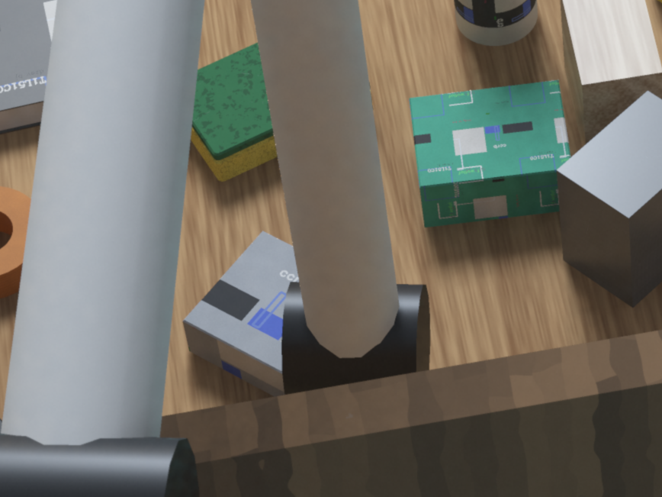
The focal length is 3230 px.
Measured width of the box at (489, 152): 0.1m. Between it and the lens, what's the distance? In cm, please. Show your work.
Actual span ≈ 10.0 cm (from the question)
Edges: (416, 162), (568, 144)
Span in pixels = √((568 - 416)² + (162 - 144)²) = 153 px
Depth = focal length · actual span / span in pixels = 3230 · 10.0 / 153 = 211.1 cm
